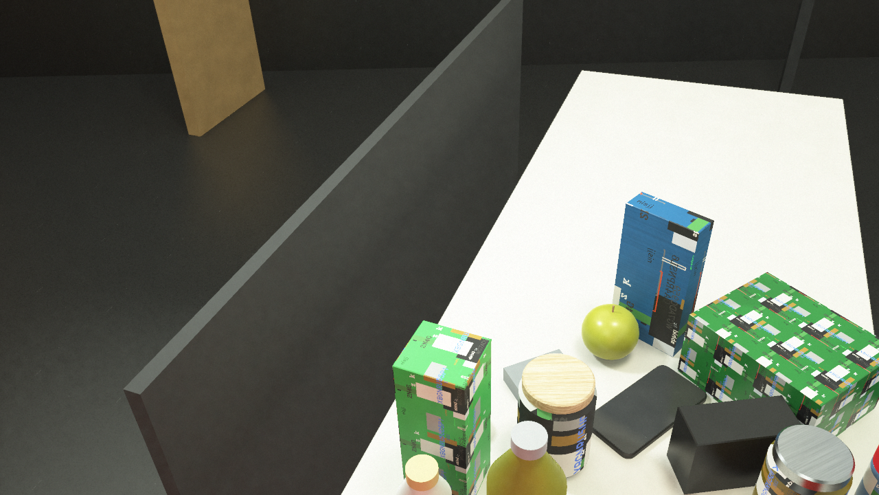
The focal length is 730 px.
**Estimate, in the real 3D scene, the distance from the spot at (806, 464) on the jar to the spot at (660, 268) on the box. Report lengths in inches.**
11 inches

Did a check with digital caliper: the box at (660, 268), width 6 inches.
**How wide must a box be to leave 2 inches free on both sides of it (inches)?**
10 inches

